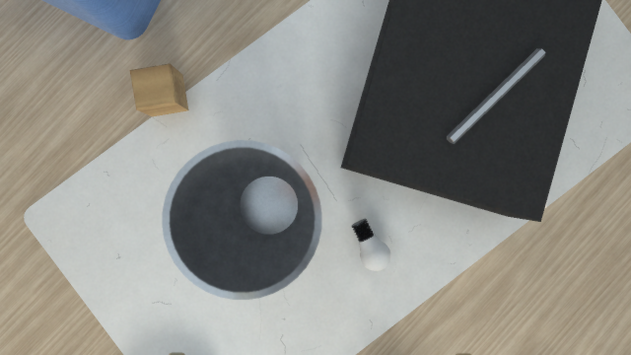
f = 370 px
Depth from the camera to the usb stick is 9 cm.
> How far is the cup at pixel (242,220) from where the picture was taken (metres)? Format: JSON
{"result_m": 0.25}
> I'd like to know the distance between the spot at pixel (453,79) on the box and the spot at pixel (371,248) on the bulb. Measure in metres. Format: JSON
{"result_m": 0.117}
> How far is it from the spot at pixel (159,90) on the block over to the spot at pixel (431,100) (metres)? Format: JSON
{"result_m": 0.17}
